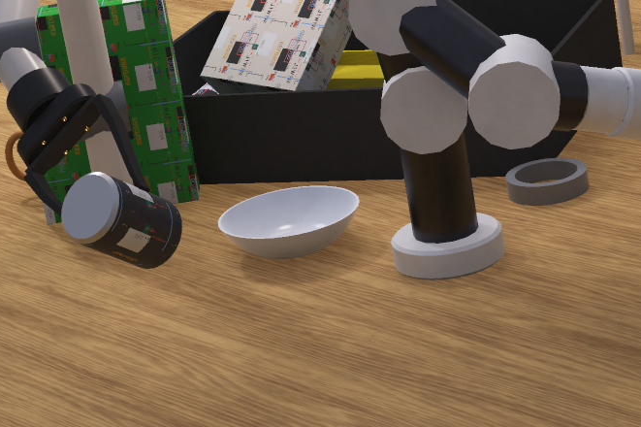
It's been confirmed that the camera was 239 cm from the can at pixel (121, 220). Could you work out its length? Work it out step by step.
Depth = 239.0 cm (from the question)
Opposite edges: (65, 198), (178, 242)
Apparent span = sqrt((178 - 65)**2 + (242 - 198)**2) = 121 px
Focal length ~ 2380 px
True span = depth * apparent span / focal length = 239.0 * 121 / 2380 = 12.2 cm
